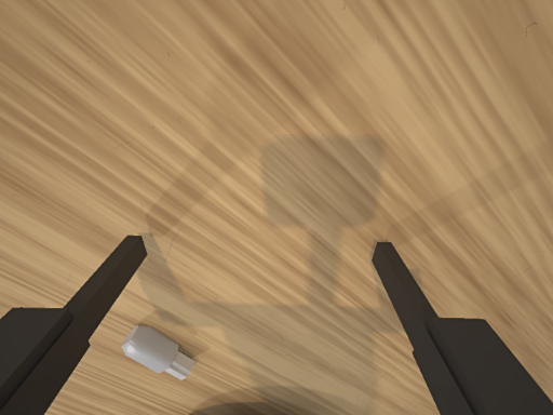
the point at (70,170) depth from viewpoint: 0.103 m.
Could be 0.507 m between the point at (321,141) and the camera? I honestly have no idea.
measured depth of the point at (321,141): 0.096 m.
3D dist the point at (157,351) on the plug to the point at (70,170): 0.109 m.
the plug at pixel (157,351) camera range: 0.143 m.
